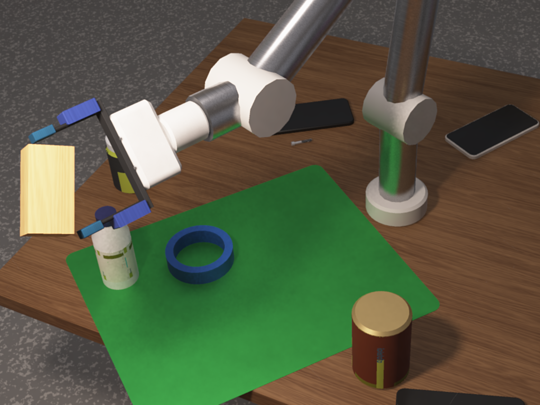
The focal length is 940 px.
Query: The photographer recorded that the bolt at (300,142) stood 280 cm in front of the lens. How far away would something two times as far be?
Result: 560 cm.
